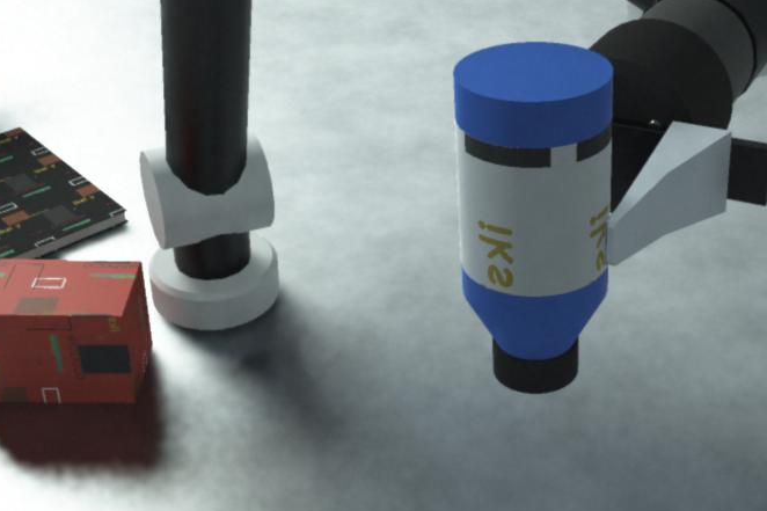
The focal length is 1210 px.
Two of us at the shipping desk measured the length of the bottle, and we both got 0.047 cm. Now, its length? I think there's been a mix-up: it looks like 11.8 cm, not 0.047 cm.
